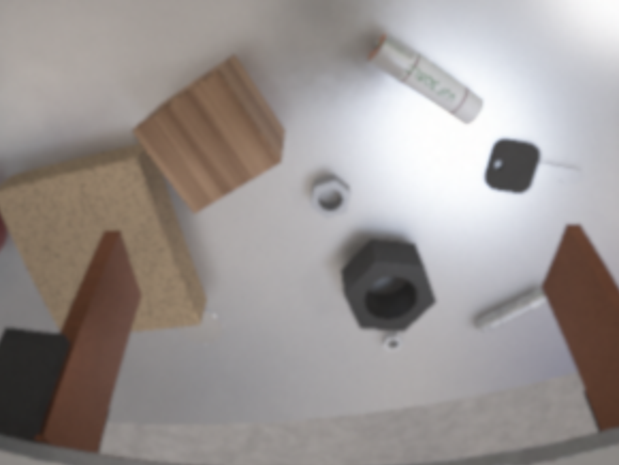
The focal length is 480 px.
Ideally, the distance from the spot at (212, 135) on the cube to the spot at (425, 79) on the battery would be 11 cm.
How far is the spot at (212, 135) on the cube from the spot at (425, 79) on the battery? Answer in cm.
8.4
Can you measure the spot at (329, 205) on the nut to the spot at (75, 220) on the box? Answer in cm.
11.4
